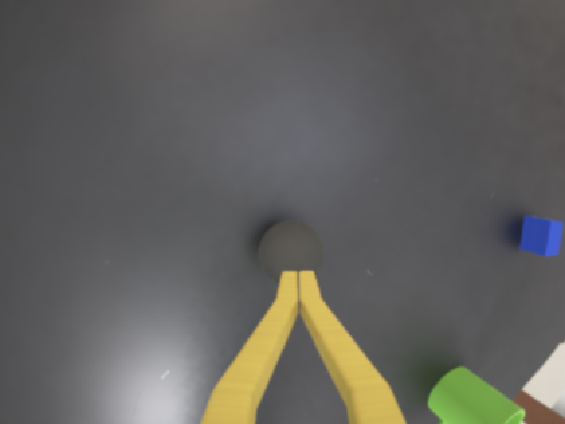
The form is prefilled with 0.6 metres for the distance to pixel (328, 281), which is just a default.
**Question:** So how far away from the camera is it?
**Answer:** 0.207 metres

